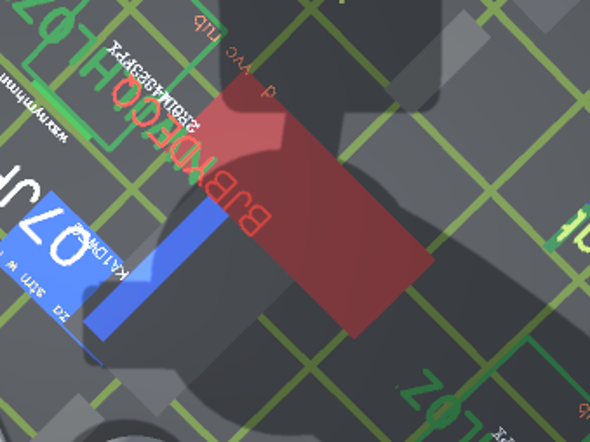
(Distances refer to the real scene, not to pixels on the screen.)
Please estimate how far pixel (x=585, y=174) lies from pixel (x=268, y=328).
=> 0.098 m
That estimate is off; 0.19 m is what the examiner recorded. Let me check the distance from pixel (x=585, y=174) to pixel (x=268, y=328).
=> 0.19 m
